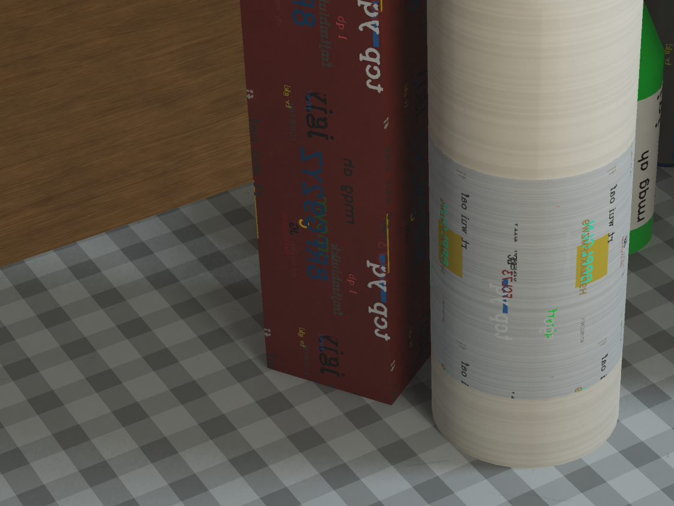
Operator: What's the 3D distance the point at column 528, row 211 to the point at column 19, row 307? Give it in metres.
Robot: approximately 0.315 m
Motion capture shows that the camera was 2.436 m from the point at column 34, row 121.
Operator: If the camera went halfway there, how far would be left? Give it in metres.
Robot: 1.218 m
